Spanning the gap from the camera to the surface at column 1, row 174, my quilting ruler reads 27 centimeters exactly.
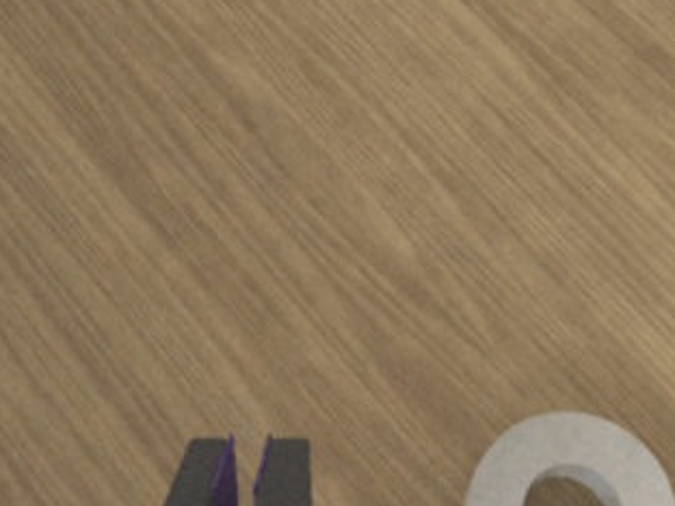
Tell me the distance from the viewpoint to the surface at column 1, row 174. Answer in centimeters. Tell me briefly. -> 27 cm, as you mentioned.
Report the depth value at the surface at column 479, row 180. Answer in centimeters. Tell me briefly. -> 26.7 cm from the camera.
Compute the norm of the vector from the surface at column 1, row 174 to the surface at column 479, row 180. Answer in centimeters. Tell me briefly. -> Straight line: 13 cm.
